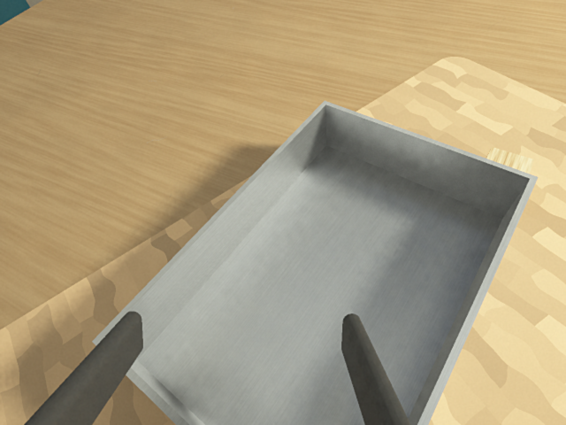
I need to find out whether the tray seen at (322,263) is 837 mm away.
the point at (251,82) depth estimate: 262 mm.
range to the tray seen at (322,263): 167 mm.
